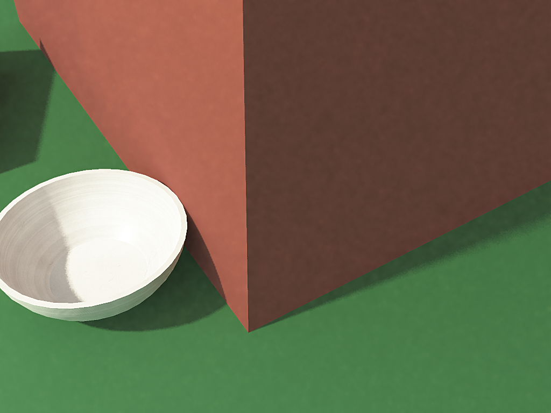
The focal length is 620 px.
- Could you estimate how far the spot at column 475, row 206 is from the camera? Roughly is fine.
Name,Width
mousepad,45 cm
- 37 cm
